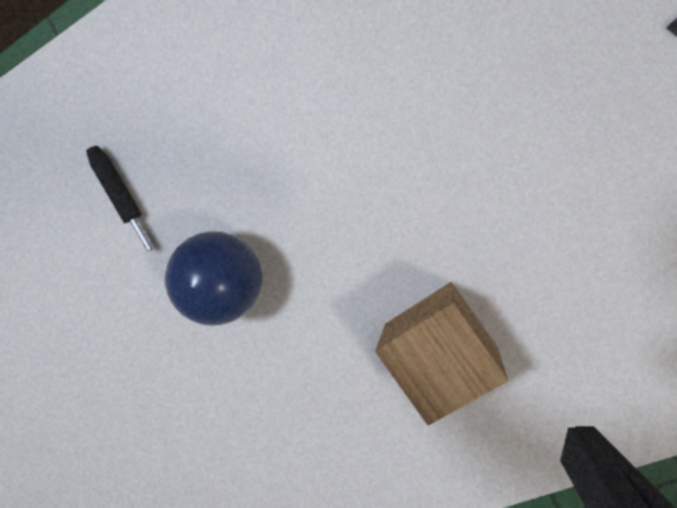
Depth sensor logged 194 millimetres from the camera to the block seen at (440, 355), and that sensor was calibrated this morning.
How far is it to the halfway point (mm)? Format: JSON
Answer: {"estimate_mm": 97}
